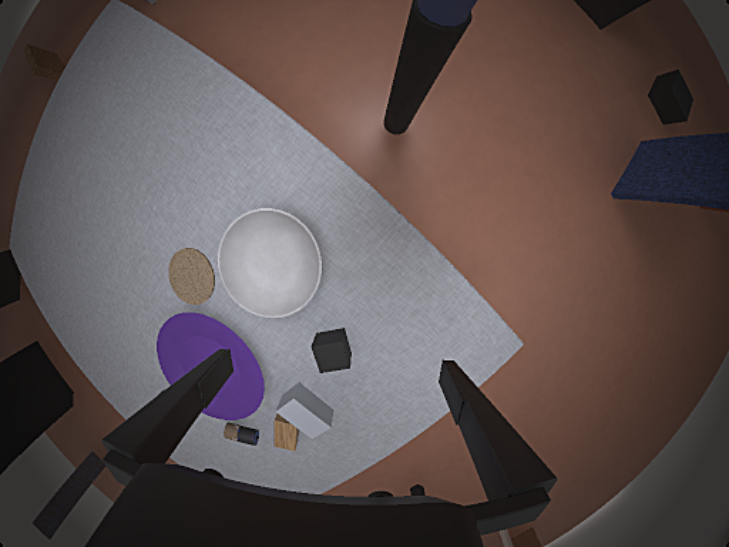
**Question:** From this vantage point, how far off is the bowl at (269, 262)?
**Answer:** 36.9 cm

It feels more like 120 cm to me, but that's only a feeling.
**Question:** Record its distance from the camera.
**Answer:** 36.9 cm

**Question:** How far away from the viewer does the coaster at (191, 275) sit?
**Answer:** 37.3 cm

